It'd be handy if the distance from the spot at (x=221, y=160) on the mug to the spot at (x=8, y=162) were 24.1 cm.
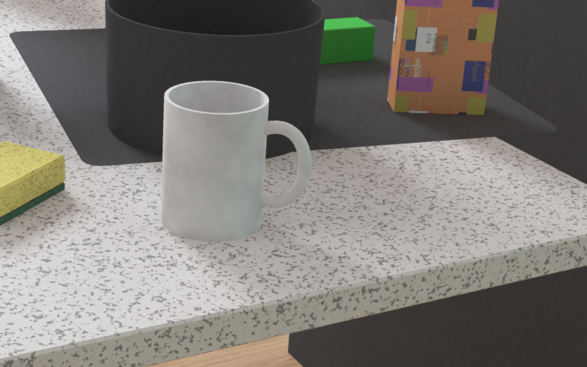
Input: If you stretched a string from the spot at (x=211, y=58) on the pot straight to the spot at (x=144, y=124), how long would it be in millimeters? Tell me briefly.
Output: About 91 millimeters, straight-line.
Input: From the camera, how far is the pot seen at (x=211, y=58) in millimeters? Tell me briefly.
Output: Close to 1049 millimeters.
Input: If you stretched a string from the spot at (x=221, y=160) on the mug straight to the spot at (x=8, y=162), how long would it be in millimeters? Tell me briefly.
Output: The distance is about 182 millimeters.
